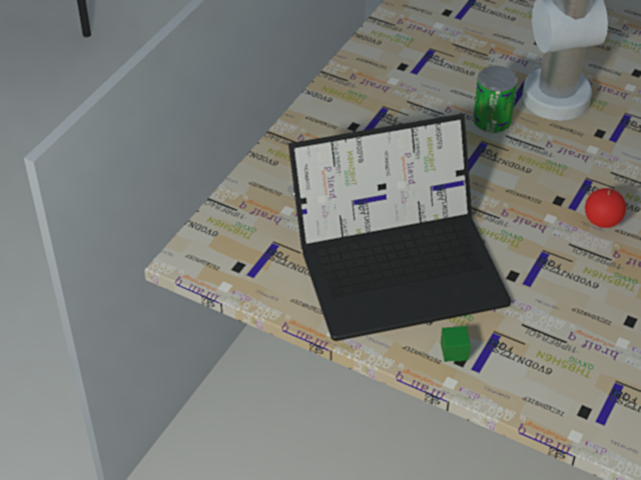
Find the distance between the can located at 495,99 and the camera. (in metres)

2.35

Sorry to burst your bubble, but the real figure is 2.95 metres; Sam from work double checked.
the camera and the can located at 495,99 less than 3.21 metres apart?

Yep

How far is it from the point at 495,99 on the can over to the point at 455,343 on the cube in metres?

0.7

